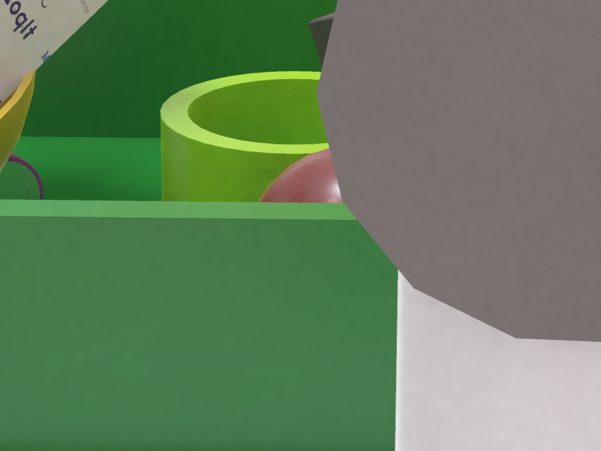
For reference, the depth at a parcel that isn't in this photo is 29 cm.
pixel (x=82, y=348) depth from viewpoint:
73 cm
